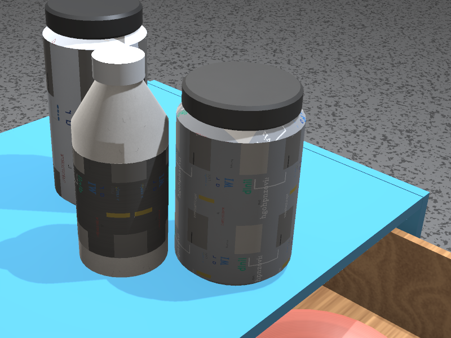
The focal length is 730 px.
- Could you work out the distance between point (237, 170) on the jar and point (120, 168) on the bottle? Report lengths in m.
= 0.068
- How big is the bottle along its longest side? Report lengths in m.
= 0.143
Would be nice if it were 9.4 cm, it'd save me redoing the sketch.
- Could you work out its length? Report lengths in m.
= 0.143
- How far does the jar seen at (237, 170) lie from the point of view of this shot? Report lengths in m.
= 0.406
